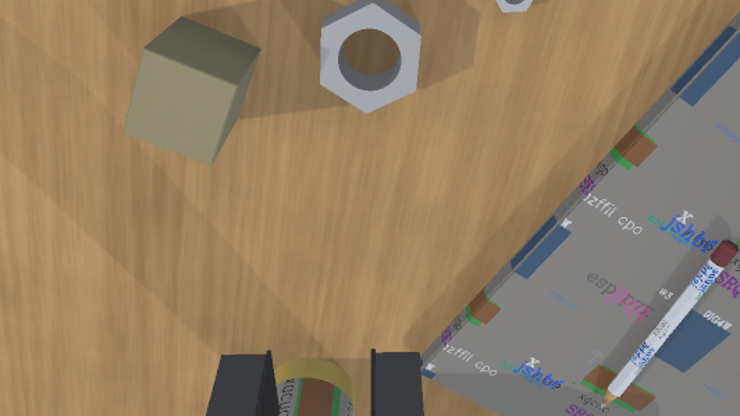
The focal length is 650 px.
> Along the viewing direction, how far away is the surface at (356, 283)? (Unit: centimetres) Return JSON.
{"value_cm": 33.4}
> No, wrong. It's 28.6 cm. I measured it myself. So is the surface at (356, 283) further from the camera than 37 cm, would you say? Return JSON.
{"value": false}
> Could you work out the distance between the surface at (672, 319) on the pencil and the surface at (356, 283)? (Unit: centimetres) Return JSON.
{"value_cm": 13.4}
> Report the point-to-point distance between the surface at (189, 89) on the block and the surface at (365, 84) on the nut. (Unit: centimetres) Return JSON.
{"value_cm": 6.1}
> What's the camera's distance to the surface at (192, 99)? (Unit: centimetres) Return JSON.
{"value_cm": 20.3}
